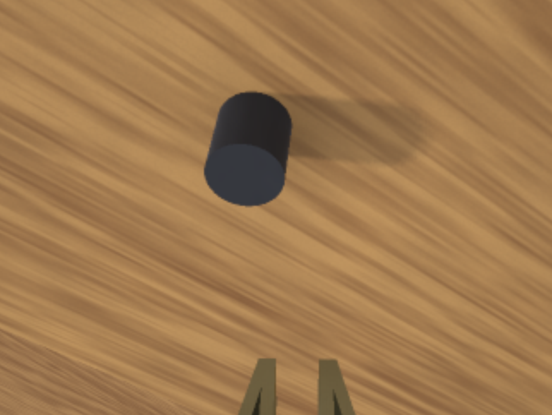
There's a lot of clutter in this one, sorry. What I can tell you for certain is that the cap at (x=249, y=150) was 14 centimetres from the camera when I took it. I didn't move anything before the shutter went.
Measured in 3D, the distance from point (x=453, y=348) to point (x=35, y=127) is 13 centimetres.
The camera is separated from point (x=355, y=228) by 18 centimetres.
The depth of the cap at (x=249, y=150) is 14 centimetres.
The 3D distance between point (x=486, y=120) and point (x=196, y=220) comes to 8 centimetres.
